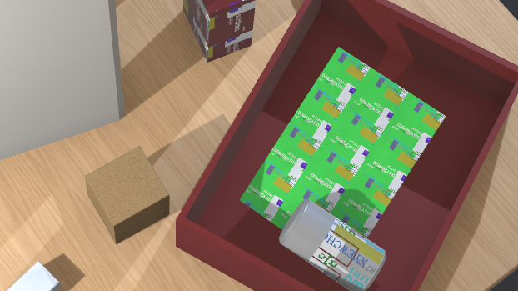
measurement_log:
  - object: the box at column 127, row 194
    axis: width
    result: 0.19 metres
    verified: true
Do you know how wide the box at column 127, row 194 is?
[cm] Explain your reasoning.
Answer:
Actual span: about 19.0 cm (given)
So the width is 19.0 cm.
